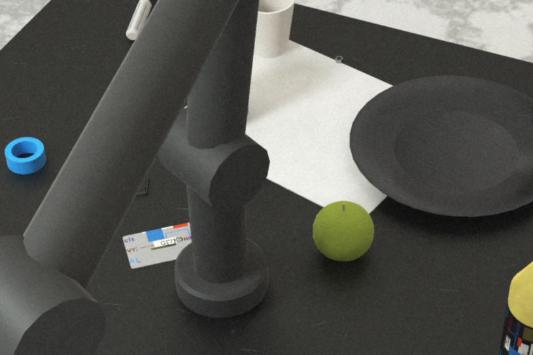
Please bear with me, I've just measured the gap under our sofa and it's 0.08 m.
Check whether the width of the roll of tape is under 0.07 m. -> Yes.
